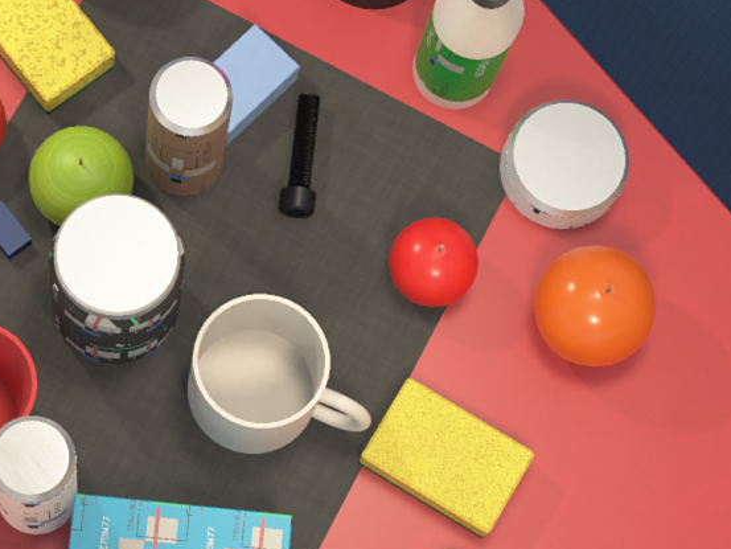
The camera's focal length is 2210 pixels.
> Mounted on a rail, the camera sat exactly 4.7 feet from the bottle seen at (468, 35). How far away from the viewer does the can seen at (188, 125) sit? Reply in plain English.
The range from the camera to the can seen at (188, 125) is 4.5 feet.
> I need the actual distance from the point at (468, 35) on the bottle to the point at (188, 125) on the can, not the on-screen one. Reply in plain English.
Straight-line distance, the point at (468, 35) on the bottle to the point at (188, 125) on the can: 0.6 feet.
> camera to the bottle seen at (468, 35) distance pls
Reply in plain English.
The camera is separated from the bottle seen at (468, 35) by 4.7 feet.
